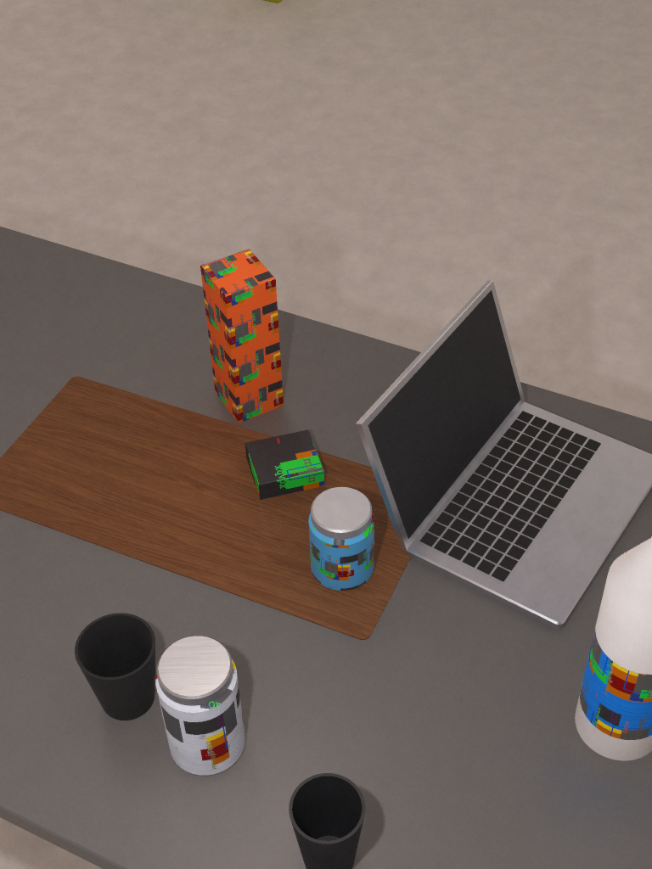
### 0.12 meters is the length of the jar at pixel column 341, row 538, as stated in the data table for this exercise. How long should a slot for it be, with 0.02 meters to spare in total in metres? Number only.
0.14

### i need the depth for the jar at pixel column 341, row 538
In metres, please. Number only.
1.3

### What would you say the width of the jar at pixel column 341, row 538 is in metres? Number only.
0.07

